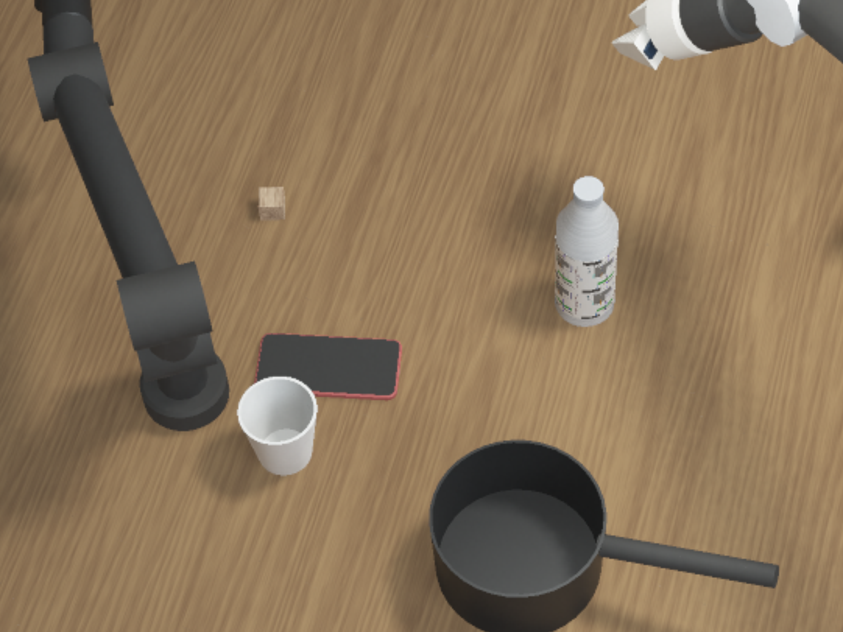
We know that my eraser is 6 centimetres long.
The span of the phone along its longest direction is 15 centimetres.
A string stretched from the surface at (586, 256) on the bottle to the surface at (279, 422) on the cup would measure 36 centimetres.
